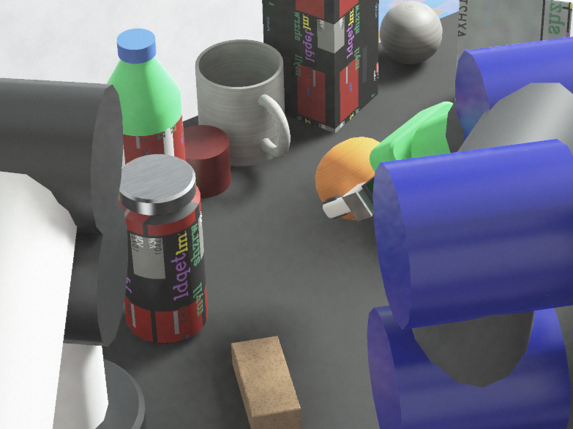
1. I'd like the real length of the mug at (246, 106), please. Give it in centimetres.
11 cm
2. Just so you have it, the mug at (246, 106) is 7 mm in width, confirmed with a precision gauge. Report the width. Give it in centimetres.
I think there's been a mix-up: it looks like 7 cm, not 7 mm.
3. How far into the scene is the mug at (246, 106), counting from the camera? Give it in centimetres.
162 cm
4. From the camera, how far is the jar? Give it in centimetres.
143 cm
